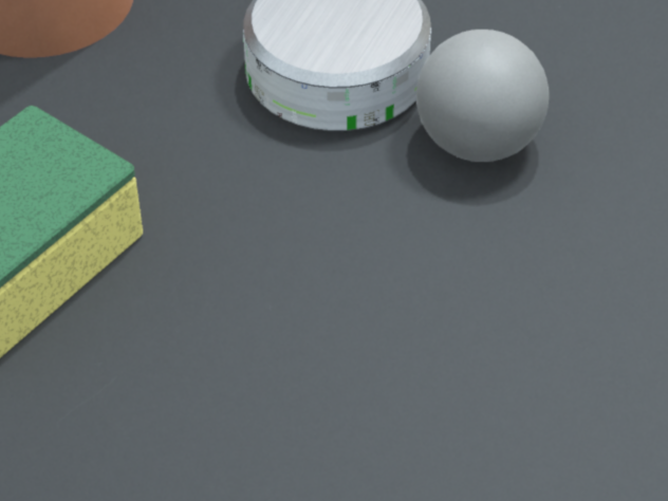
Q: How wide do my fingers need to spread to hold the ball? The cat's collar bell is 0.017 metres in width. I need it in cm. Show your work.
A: Depth ≈ 59.1 cm
Endpoints: (416, 95), (548, 95)
Apparent span = 548 − 416 = 132 px
Focal length ≈ 1410 px
True span = depth × apparent span ÷ focal length = 59.1 × 132 ÷ 1410 = 5.5 cm
